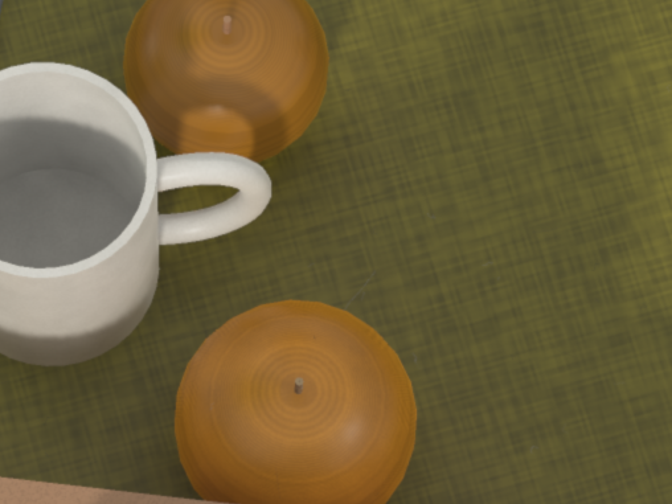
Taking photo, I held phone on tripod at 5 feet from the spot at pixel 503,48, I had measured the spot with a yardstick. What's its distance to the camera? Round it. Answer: Based on your figure, 5 feet.
